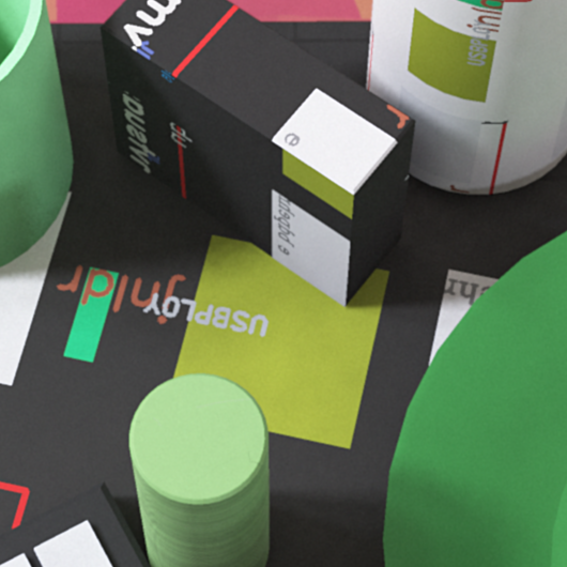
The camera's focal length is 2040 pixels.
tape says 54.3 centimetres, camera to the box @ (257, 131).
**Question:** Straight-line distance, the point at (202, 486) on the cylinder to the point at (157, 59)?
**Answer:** 12.8 centimetres

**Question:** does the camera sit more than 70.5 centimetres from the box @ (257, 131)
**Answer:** No

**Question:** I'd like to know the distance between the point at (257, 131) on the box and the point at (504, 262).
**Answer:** 10.2 centimetres

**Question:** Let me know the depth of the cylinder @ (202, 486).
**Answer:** 48.6 centimetres

